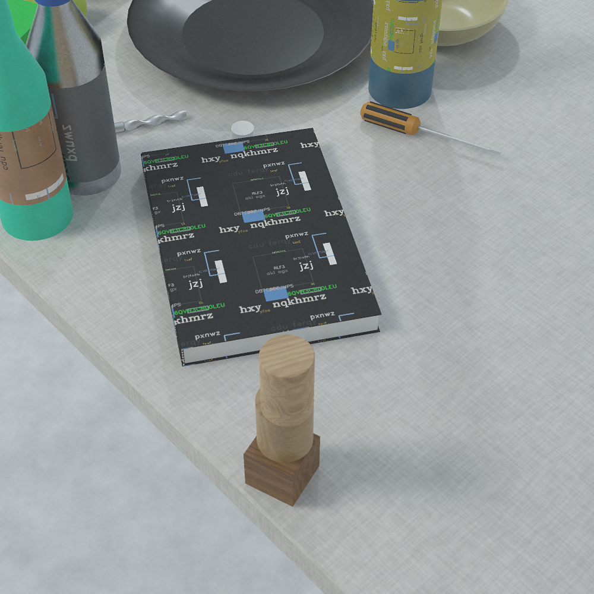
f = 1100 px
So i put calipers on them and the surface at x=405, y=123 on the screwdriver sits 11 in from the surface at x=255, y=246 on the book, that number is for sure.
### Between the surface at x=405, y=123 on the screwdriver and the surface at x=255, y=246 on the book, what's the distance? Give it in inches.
11 in.

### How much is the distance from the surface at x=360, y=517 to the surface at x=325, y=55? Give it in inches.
26.7 in.

